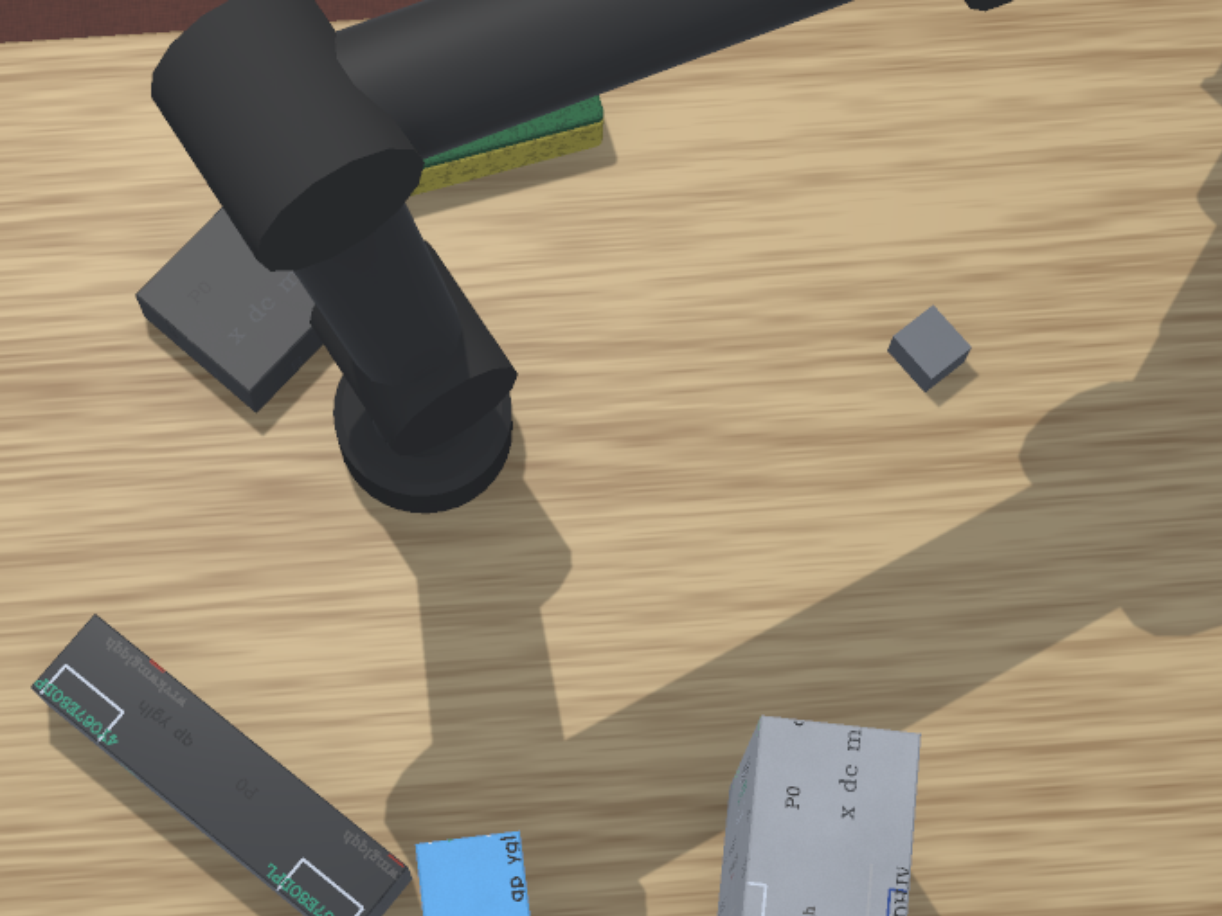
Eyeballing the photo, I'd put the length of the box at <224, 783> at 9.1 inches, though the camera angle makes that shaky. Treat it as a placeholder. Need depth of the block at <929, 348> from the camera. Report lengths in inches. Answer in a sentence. Relative to the camera, the block at <929, 348> sits at a depth of 42.1 inches.
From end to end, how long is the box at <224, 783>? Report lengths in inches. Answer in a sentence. Along its longest axis, the box at <224, 783> measures 6.8 inches.
